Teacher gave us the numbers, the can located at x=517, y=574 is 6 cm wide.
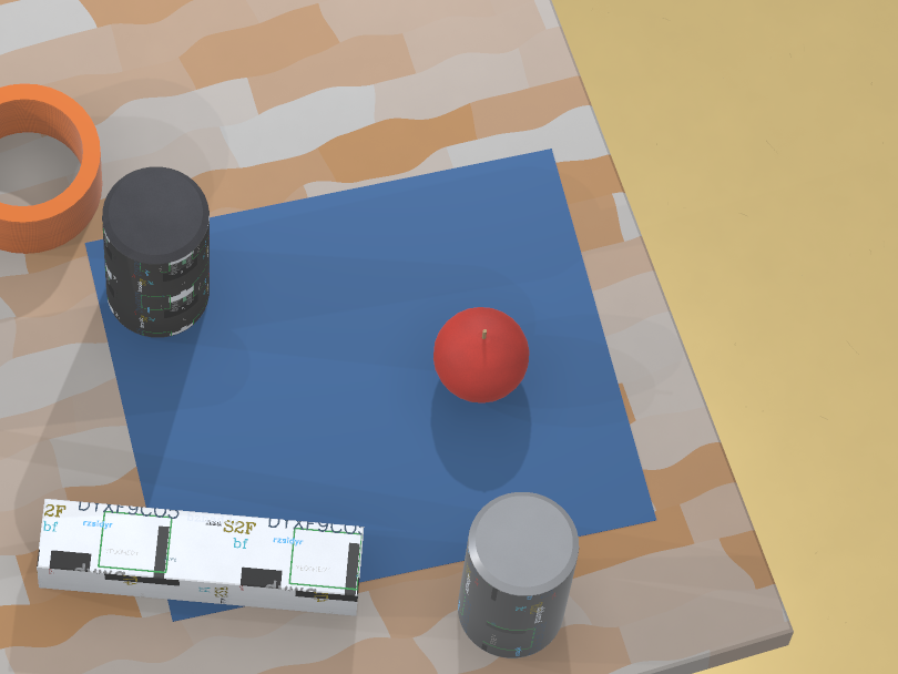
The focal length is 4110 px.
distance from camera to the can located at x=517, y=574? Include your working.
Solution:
Physical size = 6.0 cm (from the question)
Edges: (463, 566), (570, 584)
Size in pixels = sqrt((570 - 463)^2 + (584 - 566)^2) = 109 px
Depth = focal length * physical size / size in pixels = 4110 * 6.0 / 109 = 226.2 cm
